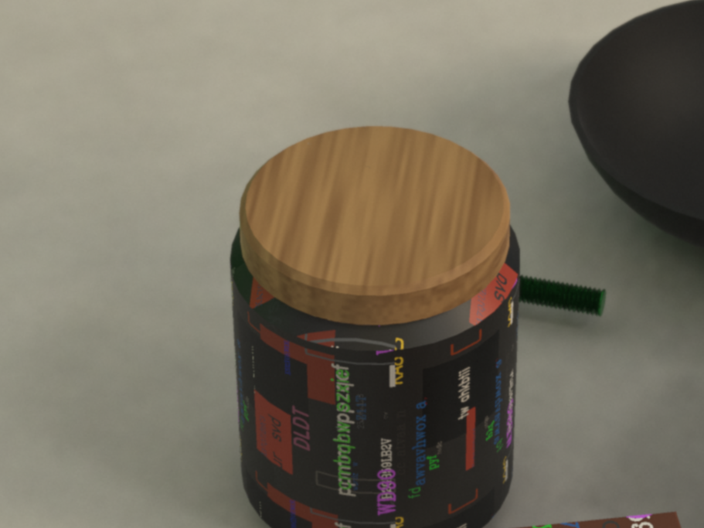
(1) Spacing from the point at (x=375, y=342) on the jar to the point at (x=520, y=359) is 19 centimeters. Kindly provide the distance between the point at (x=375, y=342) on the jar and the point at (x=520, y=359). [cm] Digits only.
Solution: 19
